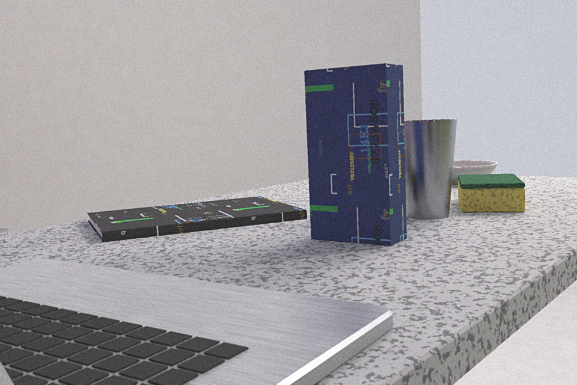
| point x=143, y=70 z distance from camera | 401.2 cm |
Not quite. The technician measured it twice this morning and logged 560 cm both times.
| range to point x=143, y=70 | 560 cm |
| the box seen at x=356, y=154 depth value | 85.3 cm |
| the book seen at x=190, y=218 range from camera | 105.5 cm |
